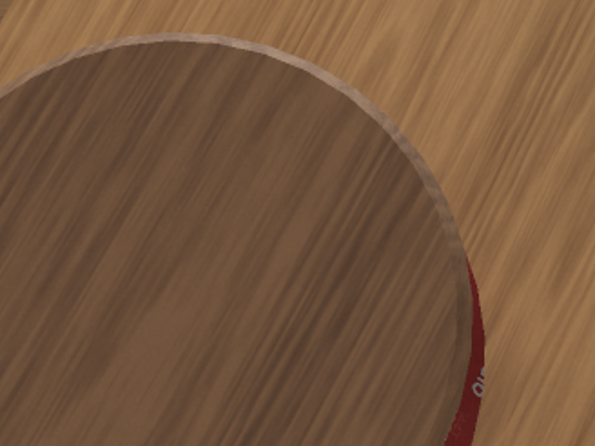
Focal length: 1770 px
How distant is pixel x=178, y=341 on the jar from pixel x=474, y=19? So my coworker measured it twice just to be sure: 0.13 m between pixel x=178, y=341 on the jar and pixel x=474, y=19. 0.13 m.
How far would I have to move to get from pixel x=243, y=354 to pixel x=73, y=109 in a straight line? 0.027 m.
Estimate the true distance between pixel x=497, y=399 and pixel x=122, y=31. 0.078 m.
